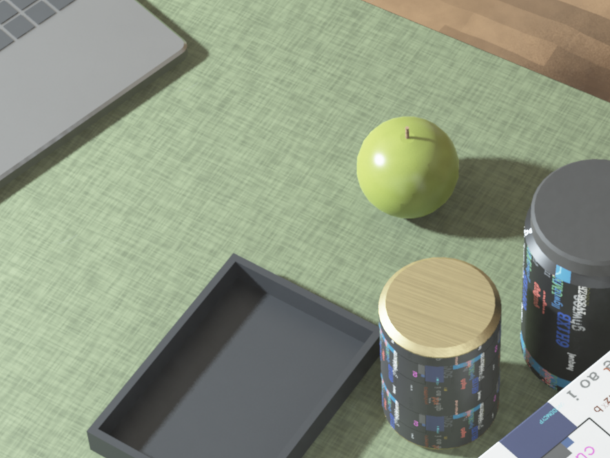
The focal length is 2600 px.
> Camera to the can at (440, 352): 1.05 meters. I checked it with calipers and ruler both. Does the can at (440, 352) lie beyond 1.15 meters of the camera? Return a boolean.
false
